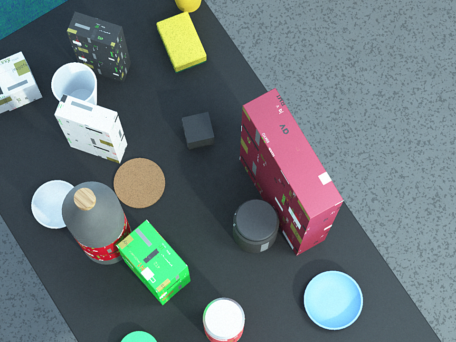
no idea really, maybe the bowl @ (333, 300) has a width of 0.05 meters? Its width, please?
0.1 meters

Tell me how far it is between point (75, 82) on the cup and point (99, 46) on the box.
0.14 meters

